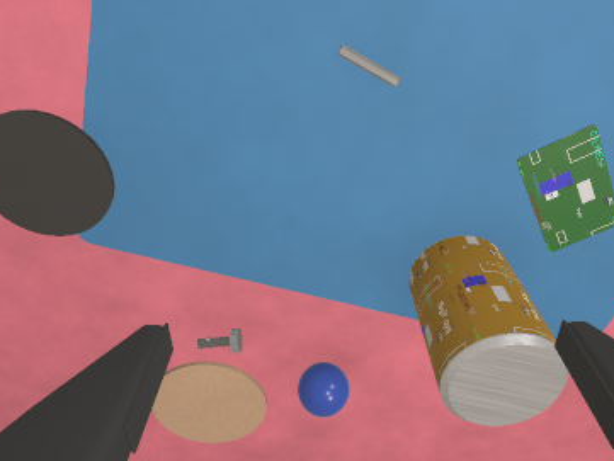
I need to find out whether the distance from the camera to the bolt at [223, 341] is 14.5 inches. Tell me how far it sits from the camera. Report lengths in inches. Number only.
15.3

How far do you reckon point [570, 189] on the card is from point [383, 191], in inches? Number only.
5.2

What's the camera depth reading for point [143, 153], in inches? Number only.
12.6

